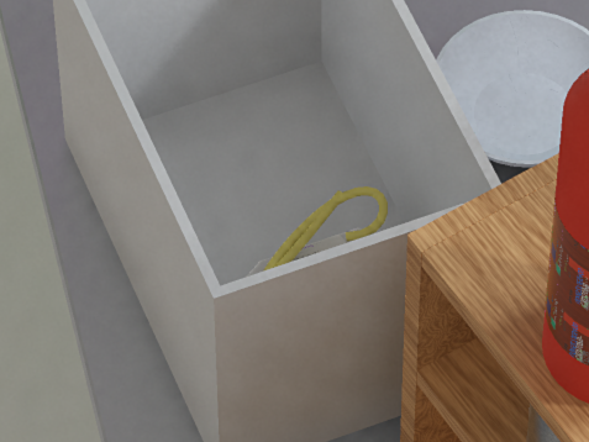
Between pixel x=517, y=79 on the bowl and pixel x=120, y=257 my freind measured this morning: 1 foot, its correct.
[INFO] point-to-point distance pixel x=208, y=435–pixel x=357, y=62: 0.9 feet
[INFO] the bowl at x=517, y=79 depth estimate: 8.8 feet
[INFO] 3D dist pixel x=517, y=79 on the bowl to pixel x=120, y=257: 1 foot
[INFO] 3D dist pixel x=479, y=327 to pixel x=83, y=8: 1.2 feet
